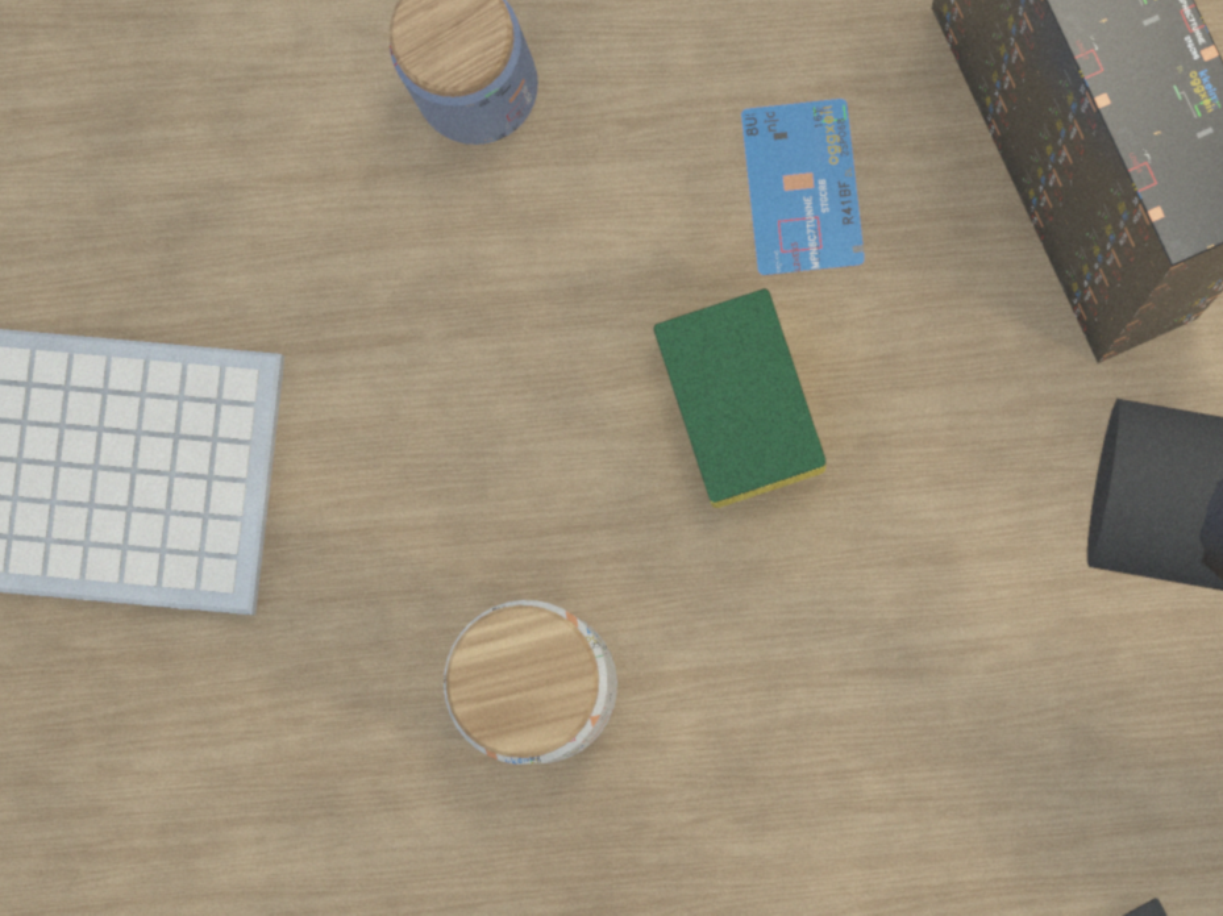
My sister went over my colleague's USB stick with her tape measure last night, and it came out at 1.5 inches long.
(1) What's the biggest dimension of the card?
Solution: Approx. 3.3 inches
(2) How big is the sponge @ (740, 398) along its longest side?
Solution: Approx. 3.7 inches
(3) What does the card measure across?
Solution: Approx. 2.1 inches
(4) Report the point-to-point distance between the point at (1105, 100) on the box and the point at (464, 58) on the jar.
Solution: Approx. 13.2 inches
